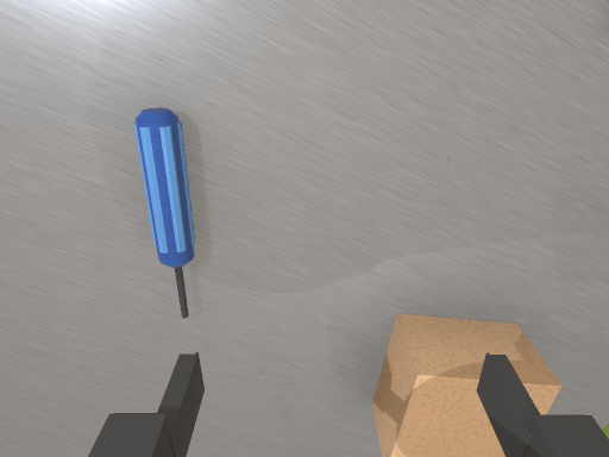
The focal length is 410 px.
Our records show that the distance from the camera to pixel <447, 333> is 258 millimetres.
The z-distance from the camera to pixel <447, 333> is 258 millimetres.
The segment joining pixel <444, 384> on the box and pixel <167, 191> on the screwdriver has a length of 182 millimetres.
